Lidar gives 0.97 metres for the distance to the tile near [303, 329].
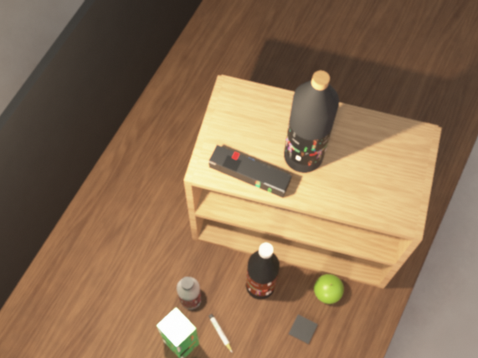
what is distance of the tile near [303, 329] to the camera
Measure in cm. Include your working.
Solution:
Depth ≈ 97.0 cm (from the question)
No estimate is needed, so the answer is 97.0 cm.
